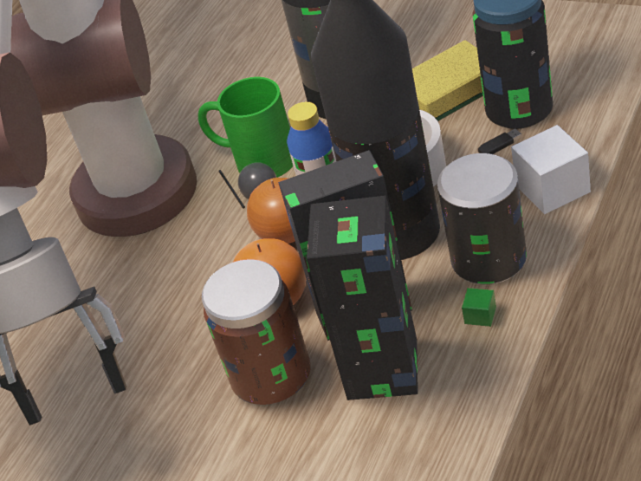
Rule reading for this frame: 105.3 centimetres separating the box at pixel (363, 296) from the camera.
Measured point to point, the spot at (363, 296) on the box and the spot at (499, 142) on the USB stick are 37.6 centimetres apart.
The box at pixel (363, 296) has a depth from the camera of 105.3 centimetres.
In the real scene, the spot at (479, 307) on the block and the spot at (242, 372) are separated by 23 centimetres, point to point.
